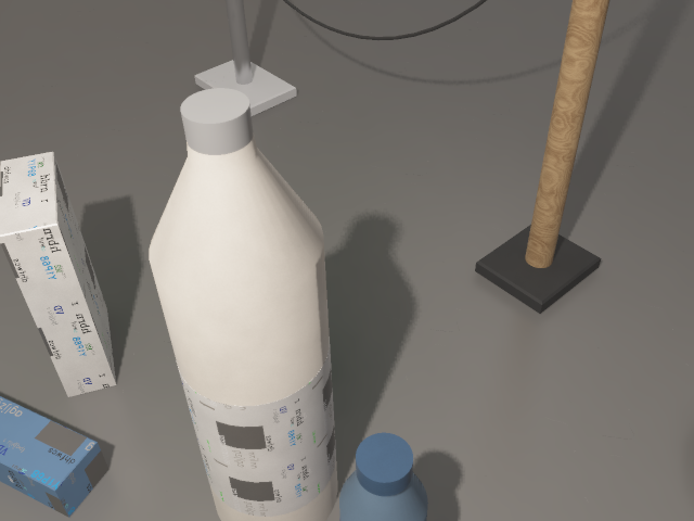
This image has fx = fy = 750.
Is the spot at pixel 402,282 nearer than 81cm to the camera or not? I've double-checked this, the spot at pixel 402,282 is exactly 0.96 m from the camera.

Nope

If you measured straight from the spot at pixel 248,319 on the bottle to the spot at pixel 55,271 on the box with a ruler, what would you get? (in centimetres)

31.4cm

